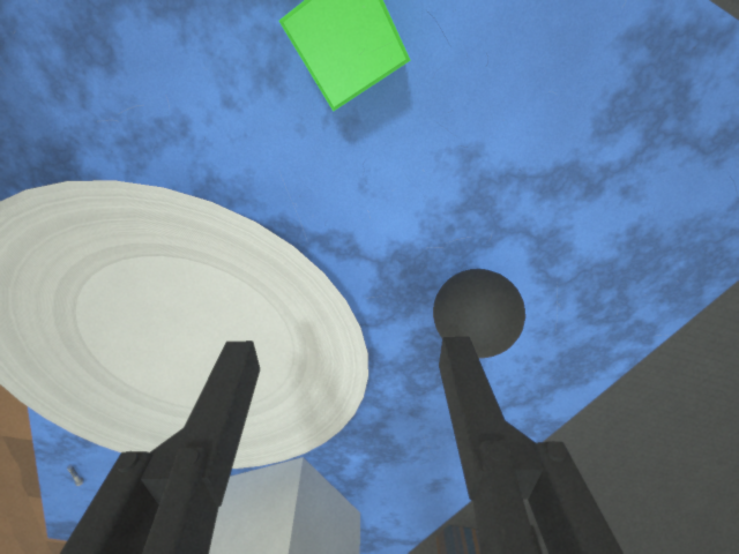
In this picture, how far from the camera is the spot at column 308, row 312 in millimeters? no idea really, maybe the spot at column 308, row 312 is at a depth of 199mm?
That's 203mm.
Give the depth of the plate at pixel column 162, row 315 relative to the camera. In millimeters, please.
That's 215mm.
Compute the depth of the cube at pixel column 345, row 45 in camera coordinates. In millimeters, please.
I'd say 117mm.
